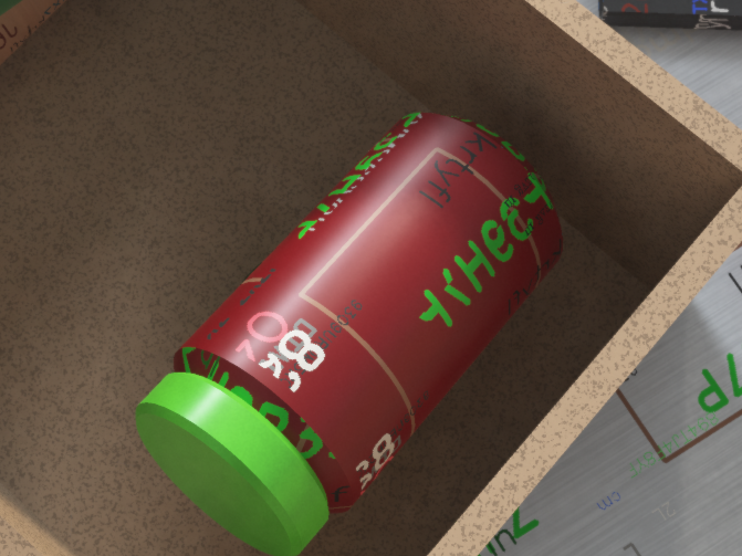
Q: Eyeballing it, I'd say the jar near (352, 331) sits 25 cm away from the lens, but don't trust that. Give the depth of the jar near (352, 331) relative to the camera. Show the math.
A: True span ≈ 13.0 cm
Endpoints: (194, 502), (522, 156)
Span in the image = √((522 − 194)² + (502 − 156)²) = 477 px
Focal length ≈ 1530 px
Depth = focal length × true span / span in the image = 1530 × 13.0 / 477 = 41.7 cm
